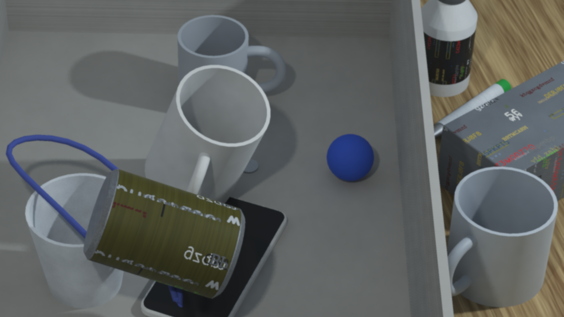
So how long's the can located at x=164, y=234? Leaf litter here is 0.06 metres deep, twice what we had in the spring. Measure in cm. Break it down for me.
Depth ≈ 123.4 cm
Edges: (93, 211), (237, 258)
Span in the image = sqrt((237 - 93)^2 + (258 - 211)^2) = 151 px
Focal length ≈ 1600 px
Physical span = depth * span in the image / focal length = 123.4 * 151 / 1600 = 11.6 cm
